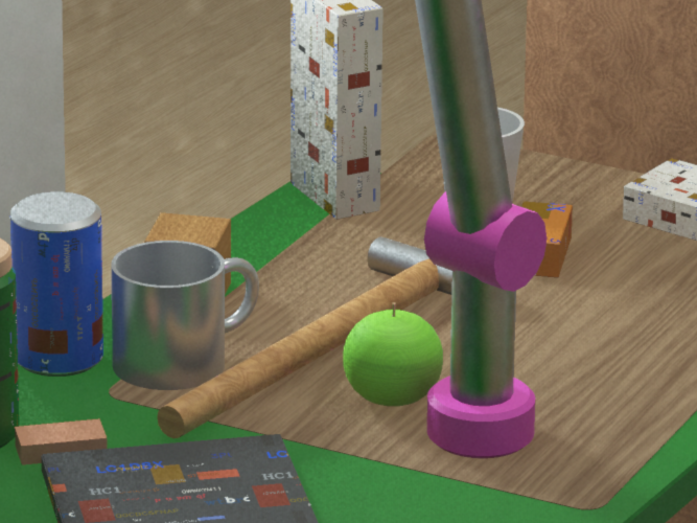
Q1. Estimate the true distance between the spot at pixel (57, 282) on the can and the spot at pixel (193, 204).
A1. about 2.15 m

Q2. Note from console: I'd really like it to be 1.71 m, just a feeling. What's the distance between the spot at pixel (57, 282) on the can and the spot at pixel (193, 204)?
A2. about 2.15 m

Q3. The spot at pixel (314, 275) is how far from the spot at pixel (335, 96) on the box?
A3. about 0.15 m

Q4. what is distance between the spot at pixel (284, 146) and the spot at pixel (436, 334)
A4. about 2.35 m

